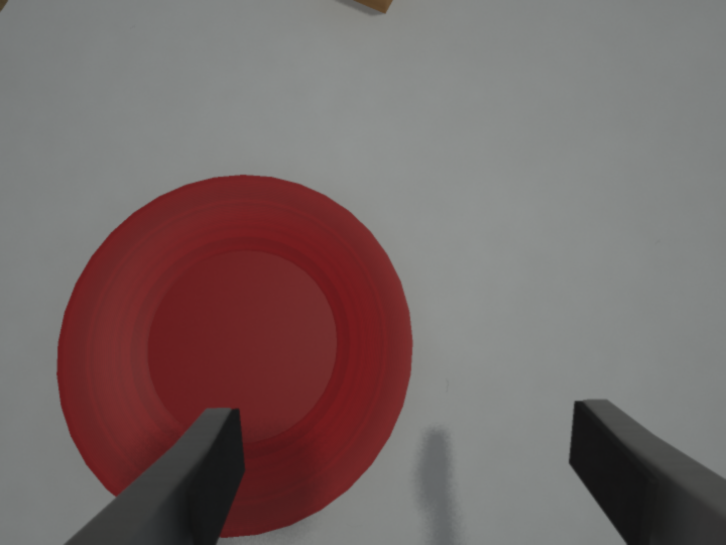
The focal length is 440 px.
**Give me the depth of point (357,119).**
Roughly 24.6 cm.

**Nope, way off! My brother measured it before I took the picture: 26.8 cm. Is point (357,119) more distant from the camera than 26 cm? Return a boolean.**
True

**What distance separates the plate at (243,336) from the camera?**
The depth is 24 cm.

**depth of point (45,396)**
The camera is 24 cm from point (45,396).

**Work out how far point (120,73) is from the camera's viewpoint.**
27.6 cm.

